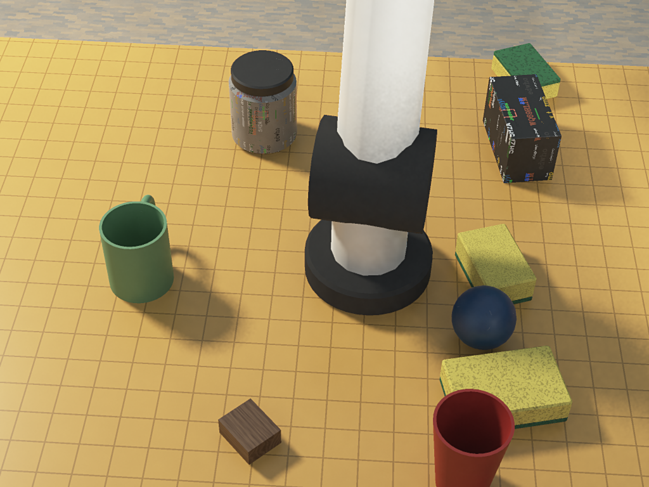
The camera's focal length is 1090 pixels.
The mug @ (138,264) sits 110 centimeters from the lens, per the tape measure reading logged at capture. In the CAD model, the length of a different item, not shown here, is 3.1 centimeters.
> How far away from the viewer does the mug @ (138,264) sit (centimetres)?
110
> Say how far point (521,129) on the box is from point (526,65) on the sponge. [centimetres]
18
